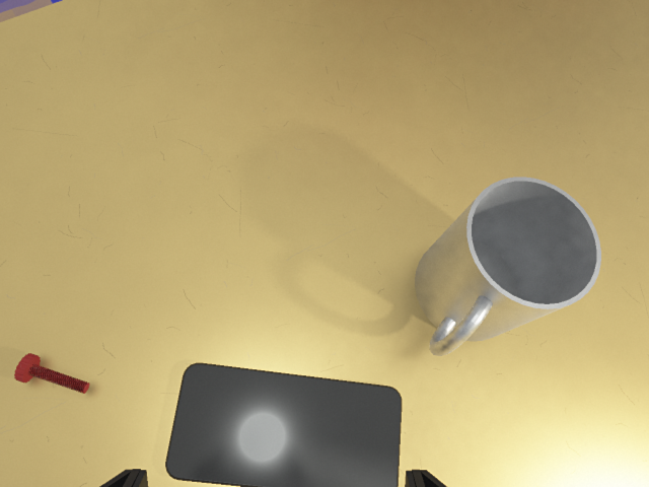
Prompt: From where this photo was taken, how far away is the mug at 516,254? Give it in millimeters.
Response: 418

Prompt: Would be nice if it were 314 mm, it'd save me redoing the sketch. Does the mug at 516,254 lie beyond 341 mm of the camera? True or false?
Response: true

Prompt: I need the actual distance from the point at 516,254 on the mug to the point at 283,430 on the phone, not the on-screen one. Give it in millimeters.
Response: 228

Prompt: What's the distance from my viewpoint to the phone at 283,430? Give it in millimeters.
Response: 362

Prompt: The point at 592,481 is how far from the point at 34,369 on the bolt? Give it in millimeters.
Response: 408

